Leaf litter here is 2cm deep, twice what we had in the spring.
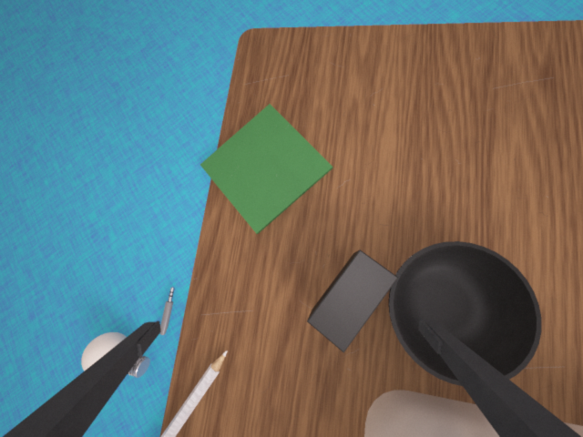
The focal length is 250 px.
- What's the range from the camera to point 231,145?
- ~26.5cm
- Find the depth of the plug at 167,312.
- ~24.2cm
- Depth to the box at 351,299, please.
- ~17.4cm
